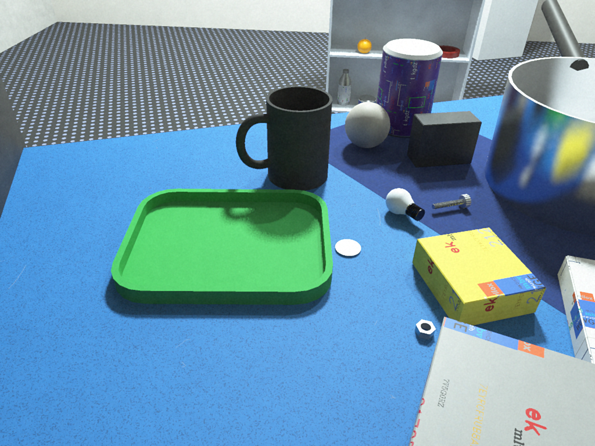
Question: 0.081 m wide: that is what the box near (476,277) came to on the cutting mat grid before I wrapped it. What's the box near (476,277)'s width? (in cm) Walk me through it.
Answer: Real size = 8.1 cm (given)
So the width is 8.1 cm.
